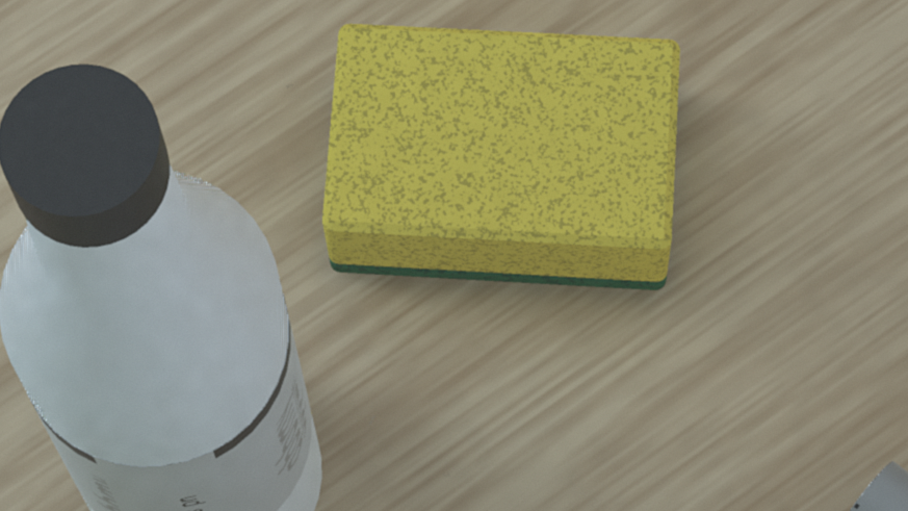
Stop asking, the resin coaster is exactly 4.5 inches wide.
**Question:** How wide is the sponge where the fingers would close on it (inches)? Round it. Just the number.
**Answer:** 3

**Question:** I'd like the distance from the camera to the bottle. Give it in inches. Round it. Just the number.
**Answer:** 24

